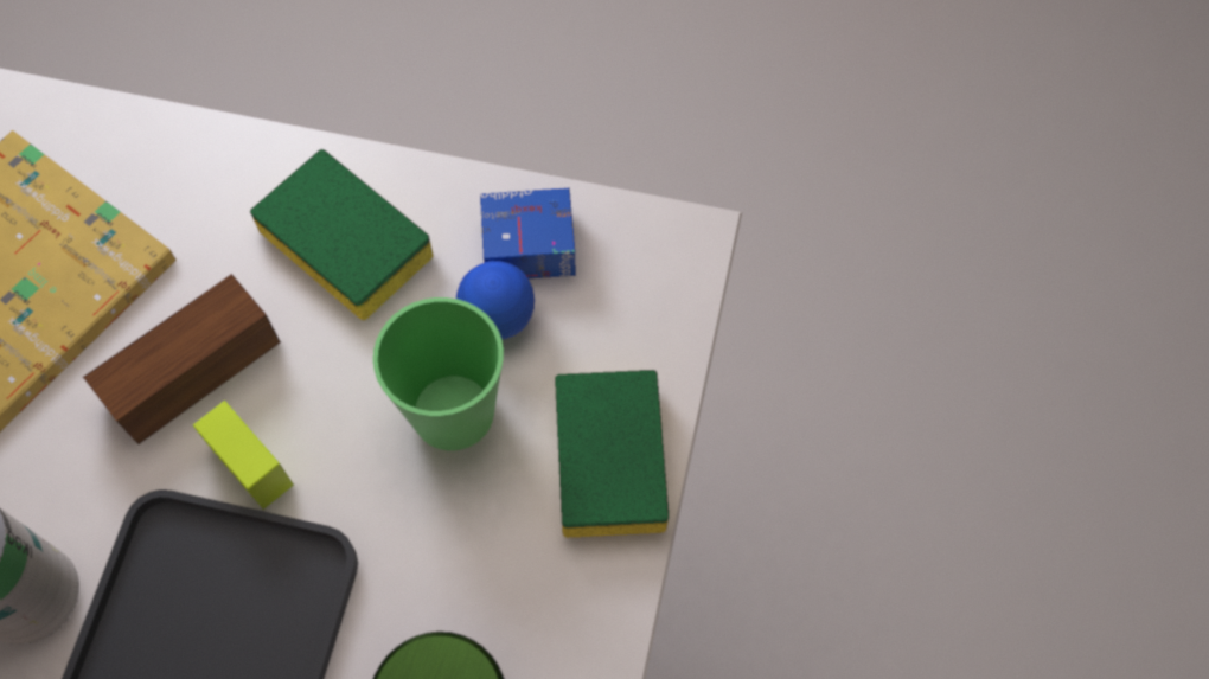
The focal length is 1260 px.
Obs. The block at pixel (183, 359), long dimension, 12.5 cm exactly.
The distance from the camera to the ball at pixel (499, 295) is 89.2 cm.
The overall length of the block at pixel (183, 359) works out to 12.5 cm.
